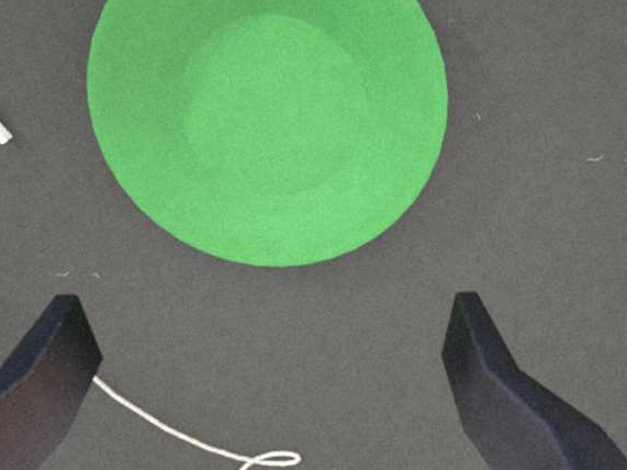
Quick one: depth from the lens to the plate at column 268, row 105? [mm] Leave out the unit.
216
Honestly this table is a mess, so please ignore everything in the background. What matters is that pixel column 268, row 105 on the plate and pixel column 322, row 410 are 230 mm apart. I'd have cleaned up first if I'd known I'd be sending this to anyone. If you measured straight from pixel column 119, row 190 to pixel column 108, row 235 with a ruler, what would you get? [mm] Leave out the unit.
30
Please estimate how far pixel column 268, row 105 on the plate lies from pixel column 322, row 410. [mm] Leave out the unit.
230
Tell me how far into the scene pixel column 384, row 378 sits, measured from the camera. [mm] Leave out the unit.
320
